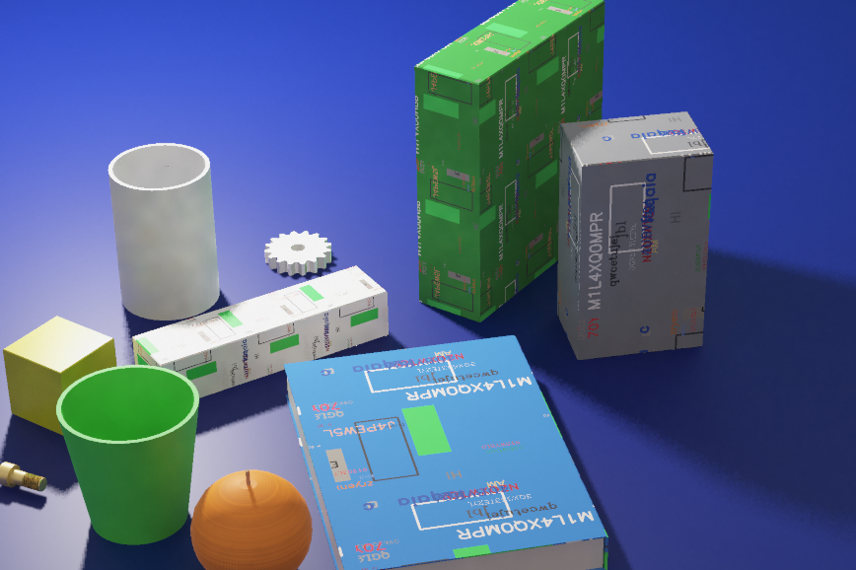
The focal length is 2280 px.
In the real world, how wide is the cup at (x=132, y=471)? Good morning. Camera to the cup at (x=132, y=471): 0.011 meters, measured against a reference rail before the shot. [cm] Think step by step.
0.011 meters can't be right, so I'll go by the picture.
Distance from the camera ≈ 143.7 cm
Edge pixels: (69, 454), (193, 454)
Size in pixels = 193 - 69 = 124 px
True size = distance from the camera * size in pixels / focal length = 143.7 * 124 / 2280 = 7.8 cm
